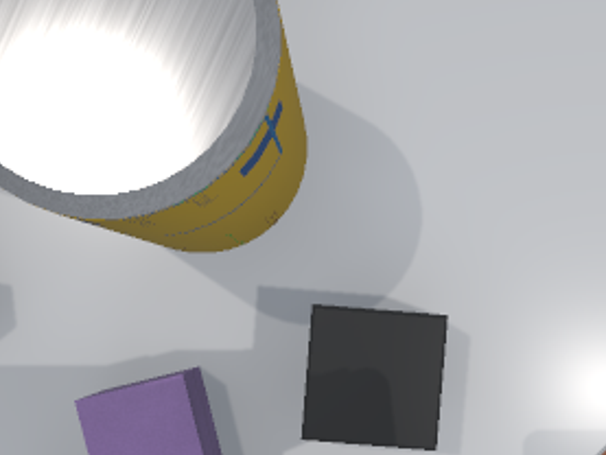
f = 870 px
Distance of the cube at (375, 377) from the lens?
23.8 centimeters
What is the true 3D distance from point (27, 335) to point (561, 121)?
18.3 centimeters
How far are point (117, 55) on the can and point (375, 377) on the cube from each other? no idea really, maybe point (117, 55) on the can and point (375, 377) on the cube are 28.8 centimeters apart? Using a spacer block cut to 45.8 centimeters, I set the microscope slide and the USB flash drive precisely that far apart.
11.7 centimeters
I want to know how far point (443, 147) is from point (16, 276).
14.2 centimeters
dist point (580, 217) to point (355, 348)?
9 centimeters
